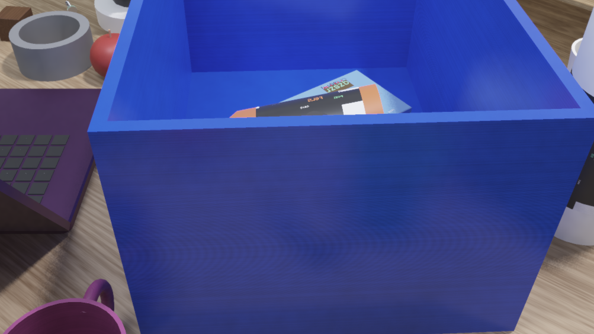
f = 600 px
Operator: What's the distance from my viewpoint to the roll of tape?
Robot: Depth: 75.1 cm.
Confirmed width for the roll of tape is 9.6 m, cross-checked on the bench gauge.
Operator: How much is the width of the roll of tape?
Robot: Roughly 9.6 cm. The 9.6 m figure must have the wrong number or unit.
